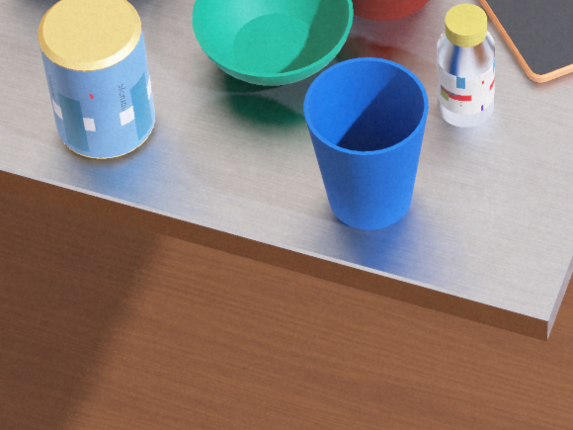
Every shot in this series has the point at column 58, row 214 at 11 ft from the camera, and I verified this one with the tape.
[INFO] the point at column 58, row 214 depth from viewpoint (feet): 11
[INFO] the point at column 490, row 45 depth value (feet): 7.4
